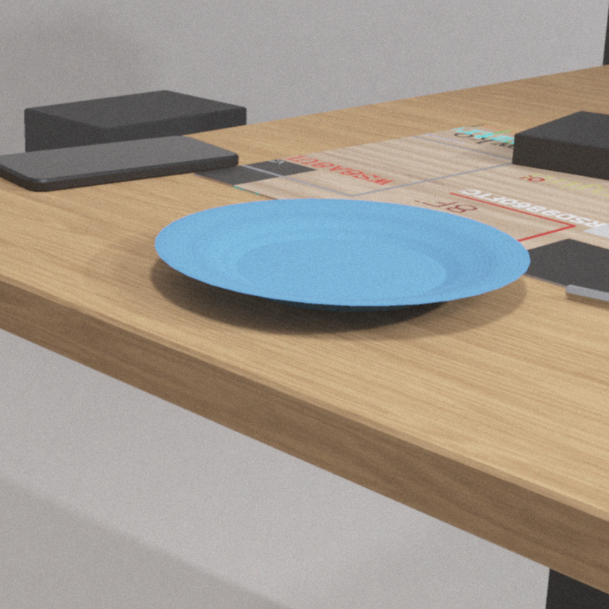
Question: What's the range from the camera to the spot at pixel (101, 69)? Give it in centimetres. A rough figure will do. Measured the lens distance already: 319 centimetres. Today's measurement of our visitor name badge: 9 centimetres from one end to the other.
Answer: 319

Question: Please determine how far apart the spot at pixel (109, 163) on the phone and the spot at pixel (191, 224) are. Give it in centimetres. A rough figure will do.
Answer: 13

